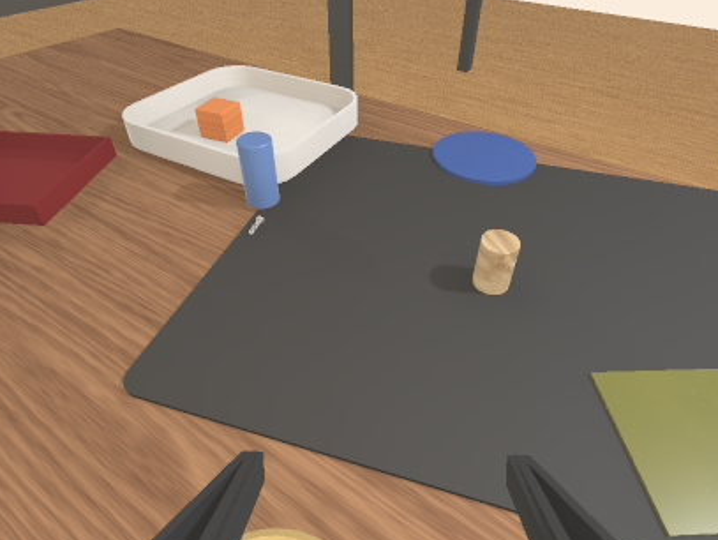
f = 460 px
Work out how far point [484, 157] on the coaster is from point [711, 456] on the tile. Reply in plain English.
Straight-line distance, point [484, 157] on the coaster to point [711, 456] on the tile: 0.308 m.

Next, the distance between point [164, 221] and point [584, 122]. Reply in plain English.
From point [164, 221] to point [584, 122] it is 2.38 m.

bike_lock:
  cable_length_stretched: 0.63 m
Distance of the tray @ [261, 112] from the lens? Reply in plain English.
The z-distance from the camera to the tray @ [261, 112] is 0.541 m.

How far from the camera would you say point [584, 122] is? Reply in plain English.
Measured from the camera, point [584, 122] is 2.262 m away.

